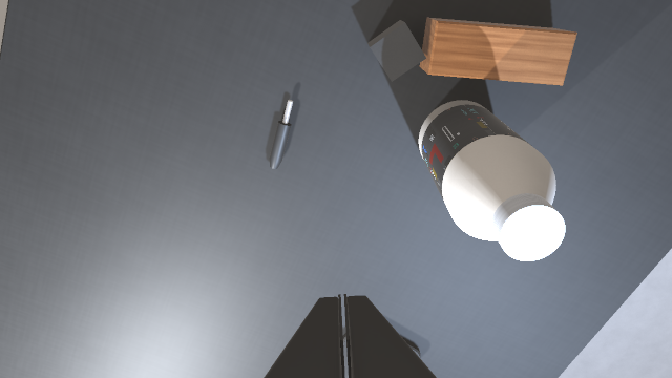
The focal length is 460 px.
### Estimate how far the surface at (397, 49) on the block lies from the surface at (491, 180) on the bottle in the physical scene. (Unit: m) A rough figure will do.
0.11

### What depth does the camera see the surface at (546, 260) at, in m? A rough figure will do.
0.39

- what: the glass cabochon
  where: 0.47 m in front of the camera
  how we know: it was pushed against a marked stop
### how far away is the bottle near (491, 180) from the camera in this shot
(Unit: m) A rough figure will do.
0.23

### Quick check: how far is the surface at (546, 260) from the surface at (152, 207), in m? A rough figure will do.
0.33

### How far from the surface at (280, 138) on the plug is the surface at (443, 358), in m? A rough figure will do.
0.26

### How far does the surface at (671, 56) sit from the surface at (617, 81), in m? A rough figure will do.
0.04

